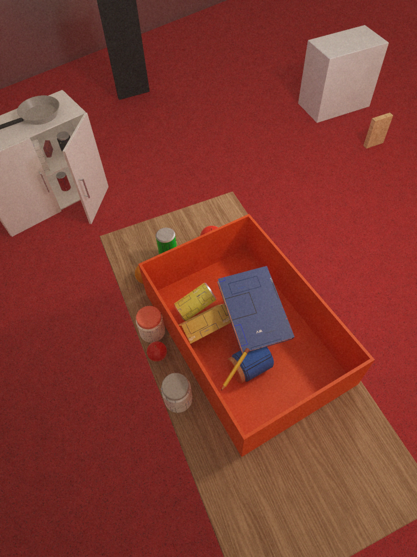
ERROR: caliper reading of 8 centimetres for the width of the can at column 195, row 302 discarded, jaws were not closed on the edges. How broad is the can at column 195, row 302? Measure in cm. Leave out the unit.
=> 6
